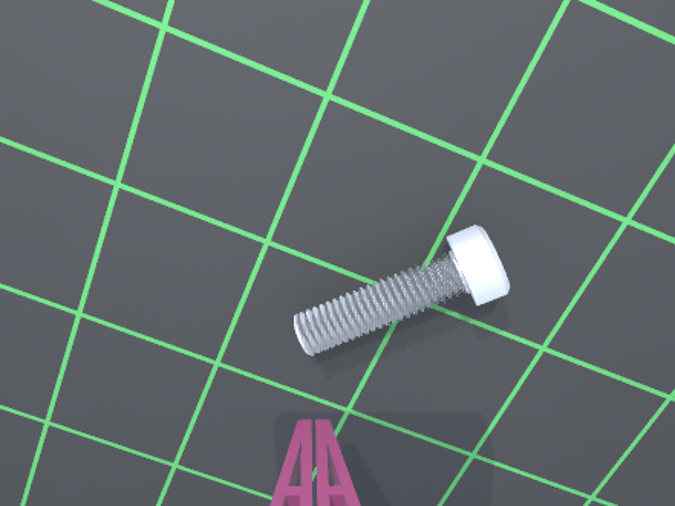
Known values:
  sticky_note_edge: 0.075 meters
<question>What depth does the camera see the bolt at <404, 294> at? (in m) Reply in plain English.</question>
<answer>That's 0.141 meters.</answer>
